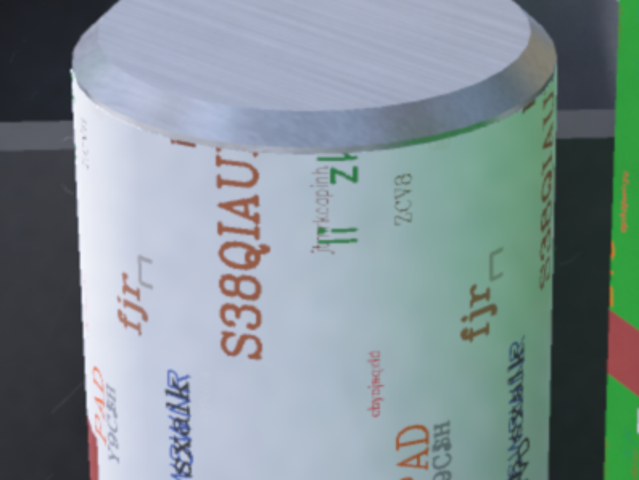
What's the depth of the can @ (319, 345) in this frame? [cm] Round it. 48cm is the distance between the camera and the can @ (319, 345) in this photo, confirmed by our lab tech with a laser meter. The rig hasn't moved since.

48cm

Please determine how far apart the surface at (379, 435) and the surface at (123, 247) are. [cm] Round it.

~5cm

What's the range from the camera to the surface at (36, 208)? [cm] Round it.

~55cm

